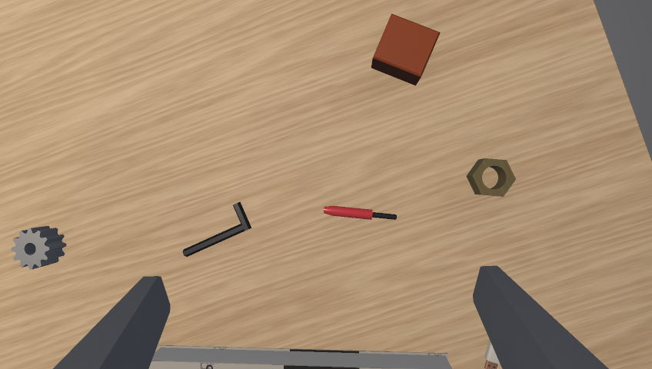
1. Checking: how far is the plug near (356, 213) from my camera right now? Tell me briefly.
259 millimetres, roughly.
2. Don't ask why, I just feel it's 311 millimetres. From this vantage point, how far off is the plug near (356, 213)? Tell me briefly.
The camera is 259 millimetres from the plug near (356, 213).
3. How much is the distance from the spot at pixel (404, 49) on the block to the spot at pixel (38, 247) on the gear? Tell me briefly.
Around 306 millimetres, point to point.
